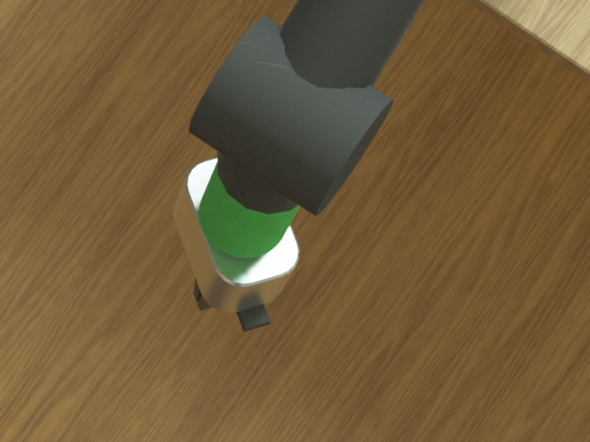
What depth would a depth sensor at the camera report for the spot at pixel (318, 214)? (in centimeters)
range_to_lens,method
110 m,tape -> About 114.9 centimeters, going by the photo. Is 110 m a typo?
